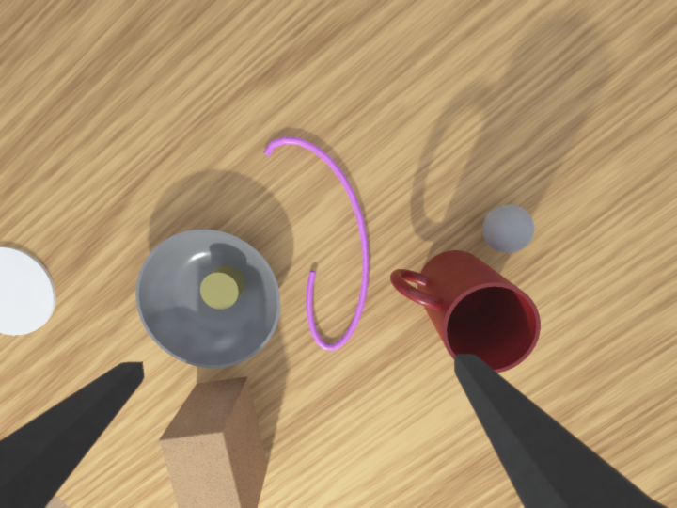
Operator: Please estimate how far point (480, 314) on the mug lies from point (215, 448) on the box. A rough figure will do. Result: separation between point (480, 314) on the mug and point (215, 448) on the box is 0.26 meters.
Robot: 0.26 meters
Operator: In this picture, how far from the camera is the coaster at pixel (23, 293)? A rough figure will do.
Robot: 0.42 meters
